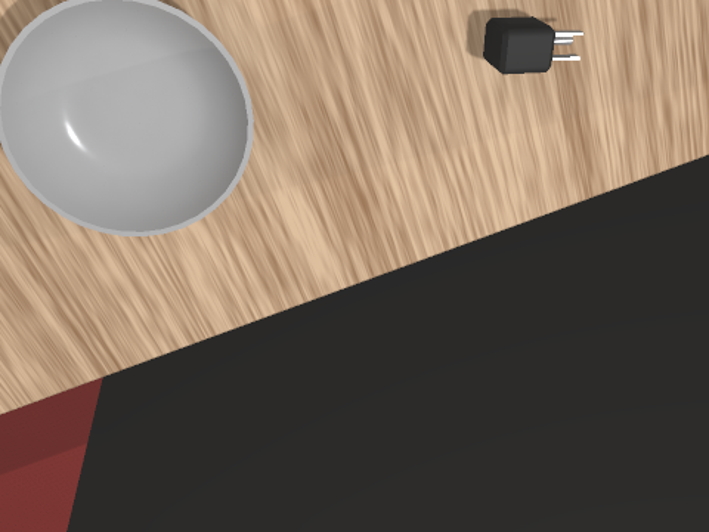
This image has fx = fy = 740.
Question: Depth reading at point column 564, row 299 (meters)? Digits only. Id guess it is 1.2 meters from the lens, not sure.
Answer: 0.958

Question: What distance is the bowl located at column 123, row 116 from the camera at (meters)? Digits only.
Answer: 0.399

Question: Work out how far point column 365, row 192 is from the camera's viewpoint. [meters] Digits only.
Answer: 0.447

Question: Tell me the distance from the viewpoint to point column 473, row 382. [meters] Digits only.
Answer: 0.887

